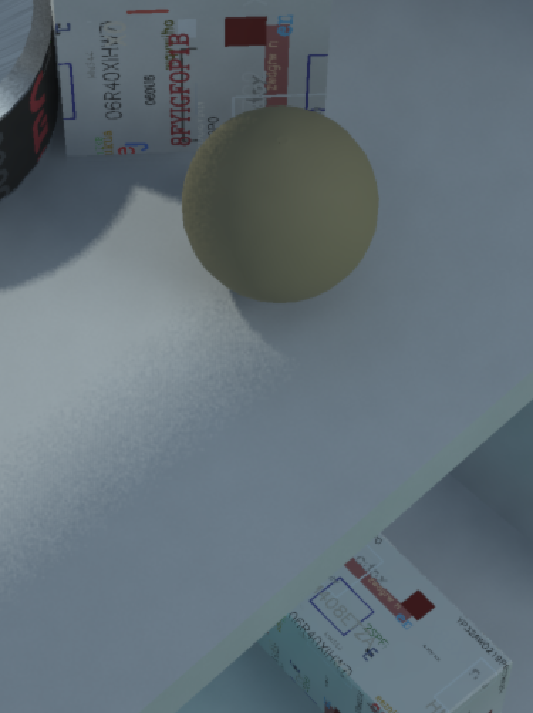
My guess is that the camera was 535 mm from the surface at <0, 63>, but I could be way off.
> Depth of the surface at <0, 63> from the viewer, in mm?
Approx. 477 mm.
